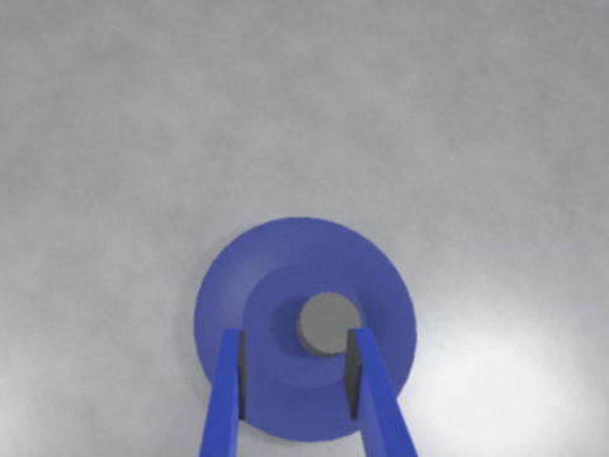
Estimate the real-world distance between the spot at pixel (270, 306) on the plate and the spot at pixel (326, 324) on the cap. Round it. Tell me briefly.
Just about 0.06 m.
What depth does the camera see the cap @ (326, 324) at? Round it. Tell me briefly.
Close to 0.44 m.
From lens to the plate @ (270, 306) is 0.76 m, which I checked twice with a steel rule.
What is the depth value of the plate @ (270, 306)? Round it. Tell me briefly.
0.76 m from the camera.
